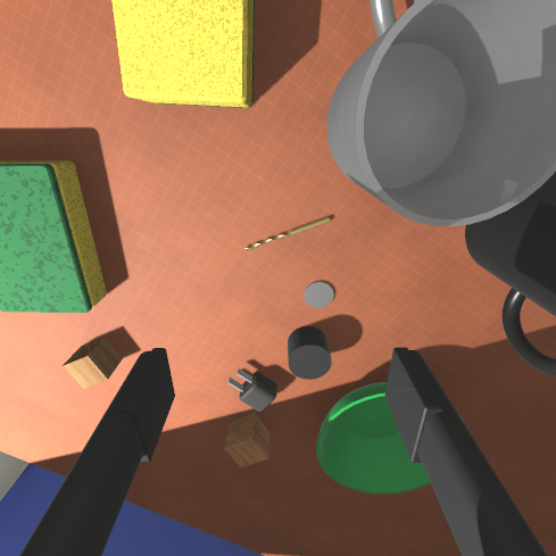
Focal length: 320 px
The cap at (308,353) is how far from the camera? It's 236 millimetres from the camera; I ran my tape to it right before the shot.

It's 236 millimetres away.

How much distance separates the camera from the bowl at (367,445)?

The camera is 302 millimetres from the bowl at (367,445).

